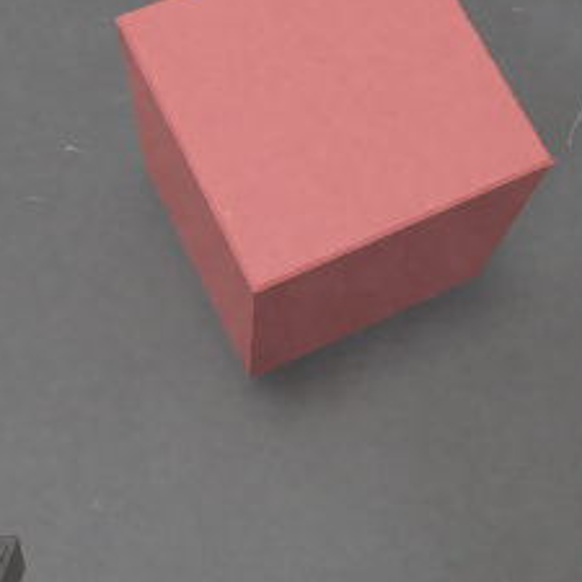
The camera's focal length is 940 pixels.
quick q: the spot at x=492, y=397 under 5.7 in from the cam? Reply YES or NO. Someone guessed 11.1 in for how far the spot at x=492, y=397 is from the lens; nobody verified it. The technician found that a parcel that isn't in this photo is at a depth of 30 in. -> NO
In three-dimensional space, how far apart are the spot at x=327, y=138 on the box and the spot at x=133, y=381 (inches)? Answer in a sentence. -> Measured point to point, the spot at x=327, y=138 on the box and the spot at x=133, y=381 are 3.2 in apart.
